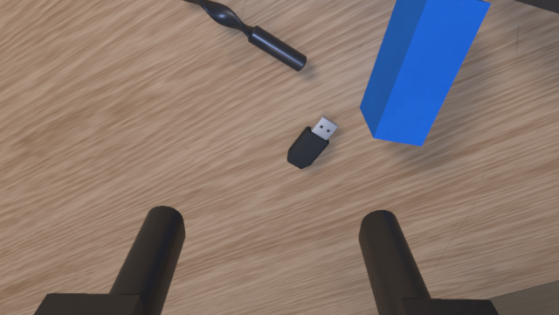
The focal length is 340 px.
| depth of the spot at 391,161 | 23.5 cm |
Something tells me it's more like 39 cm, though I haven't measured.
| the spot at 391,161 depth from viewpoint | 23.5 cm |
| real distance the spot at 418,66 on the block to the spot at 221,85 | 10.9 cm |
